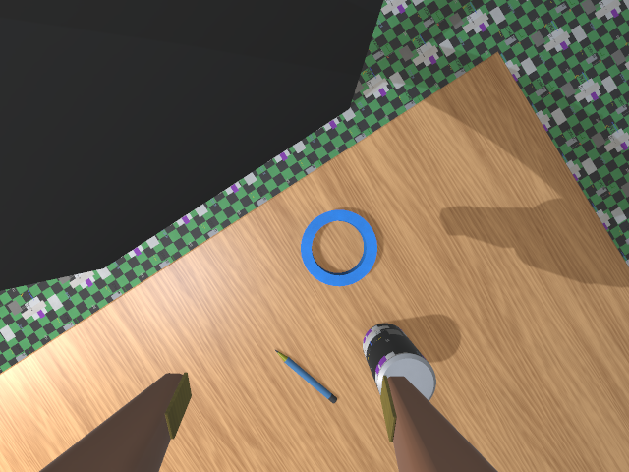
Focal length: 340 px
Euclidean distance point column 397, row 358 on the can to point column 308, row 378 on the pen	7 in
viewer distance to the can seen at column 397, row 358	15 in
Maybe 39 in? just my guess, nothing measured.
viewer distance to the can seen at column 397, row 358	15 in
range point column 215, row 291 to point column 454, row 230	14 in
